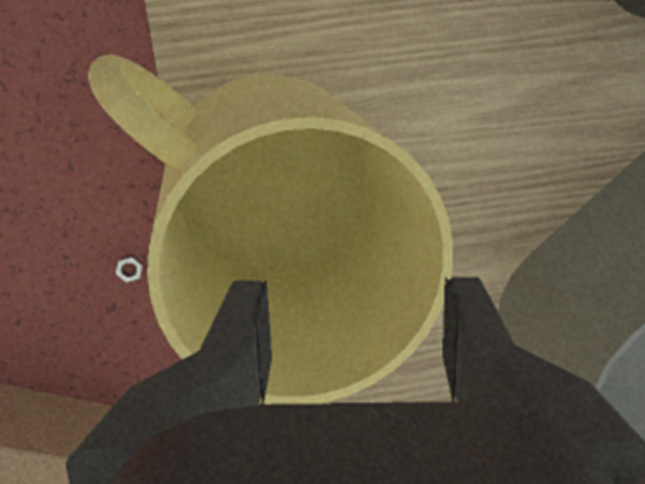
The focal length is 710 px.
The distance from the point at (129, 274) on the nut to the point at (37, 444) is 74 mm.
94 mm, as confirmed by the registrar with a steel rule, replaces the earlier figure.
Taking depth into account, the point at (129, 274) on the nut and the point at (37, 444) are 94 mm apart.
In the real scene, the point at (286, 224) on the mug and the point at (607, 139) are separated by 193 mm, point to point.
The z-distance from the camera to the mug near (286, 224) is 388 mm.
